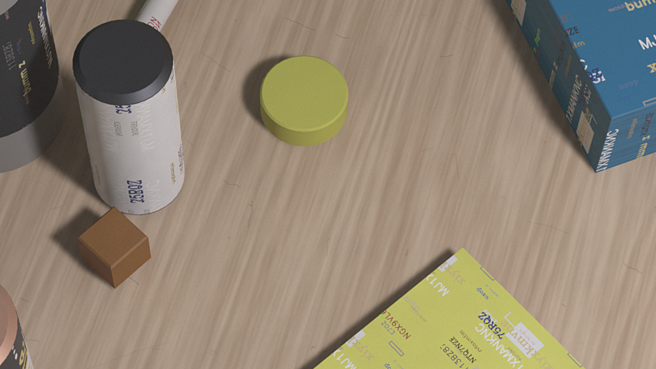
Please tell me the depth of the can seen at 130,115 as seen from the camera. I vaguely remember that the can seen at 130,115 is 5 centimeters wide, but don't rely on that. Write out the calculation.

Real size ≈ 5.2 cm
Edge pixels: (83, 126), (177, 108)
Size in pixels = √((177 - 83)² + (126 - 108)²) = 96 px
Focal length ≈ 1910 px
Depth = focal length · real size / size in pixels = 1910 · 5.2 / 96 = 103.5 cm
